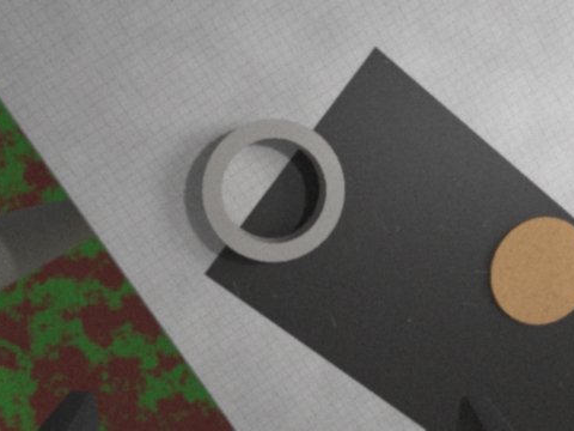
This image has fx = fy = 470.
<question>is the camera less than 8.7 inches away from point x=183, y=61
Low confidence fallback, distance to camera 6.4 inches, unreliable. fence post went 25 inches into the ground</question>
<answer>No.</answer>
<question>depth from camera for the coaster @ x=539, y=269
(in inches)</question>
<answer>15.6 inches.</answer>
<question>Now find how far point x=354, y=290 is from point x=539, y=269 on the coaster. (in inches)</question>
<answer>6.2 inches.</answer>
